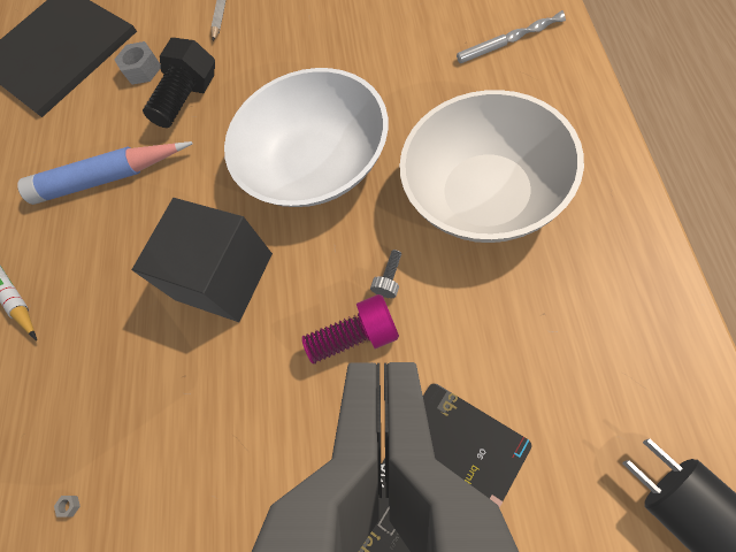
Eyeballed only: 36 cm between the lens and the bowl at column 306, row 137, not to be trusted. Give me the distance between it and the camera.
32.5 cm
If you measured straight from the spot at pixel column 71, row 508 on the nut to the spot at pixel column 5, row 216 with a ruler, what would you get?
20.6 cm
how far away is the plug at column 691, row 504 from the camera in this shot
19.3 cm
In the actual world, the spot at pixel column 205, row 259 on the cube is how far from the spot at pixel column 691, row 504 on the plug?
23 cm
